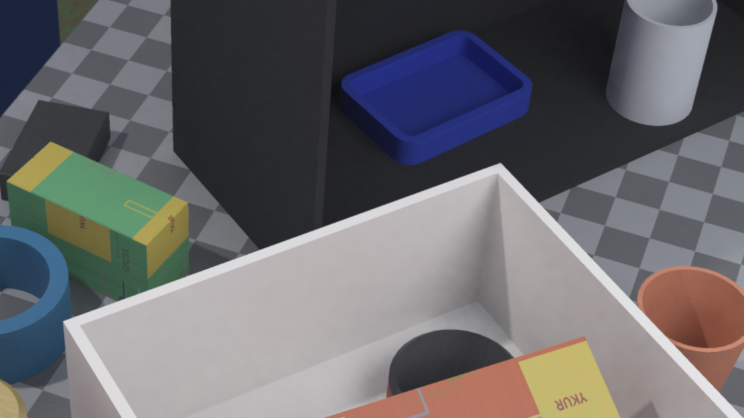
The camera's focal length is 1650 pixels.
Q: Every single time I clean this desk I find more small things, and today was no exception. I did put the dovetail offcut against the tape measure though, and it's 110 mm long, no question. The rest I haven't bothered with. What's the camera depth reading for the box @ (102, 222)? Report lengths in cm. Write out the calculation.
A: Actual size: about 13.2 cm
Endpoints: (7, 187), (188, 267)
Size in pixels = sqrt((188 - 7)^2 + (267 - 187)^2) = 198 px
Distance = focal length * actual size / size in pixels = 1650 * 13.2 / 198 = 110.0 cm
